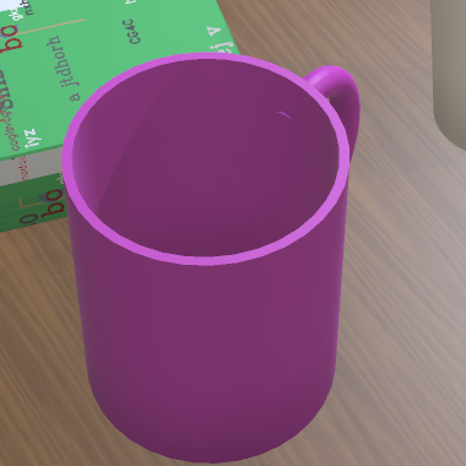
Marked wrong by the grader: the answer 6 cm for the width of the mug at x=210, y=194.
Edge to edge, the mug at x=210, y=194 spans 8 cm.
